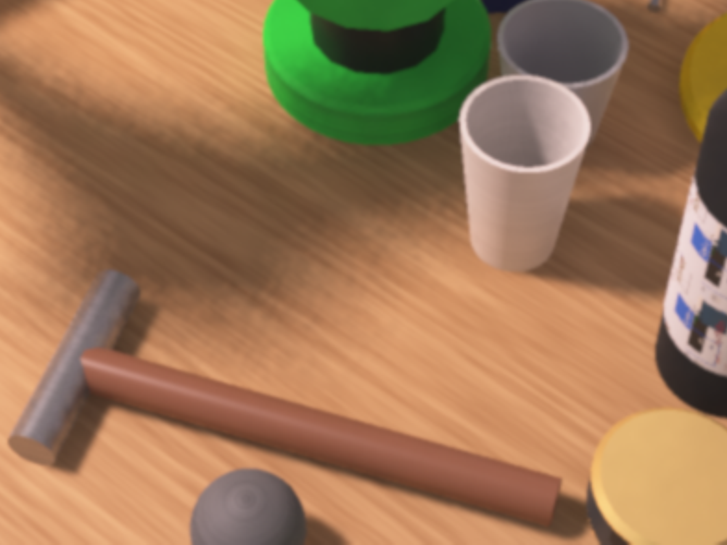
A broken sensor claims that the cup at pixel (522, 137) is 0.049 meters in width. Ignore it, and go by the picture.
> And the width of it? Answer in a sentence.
My estimate is 0.06 meters.
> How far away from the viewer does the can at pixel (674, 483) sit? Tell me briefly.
0.81 meters or so.
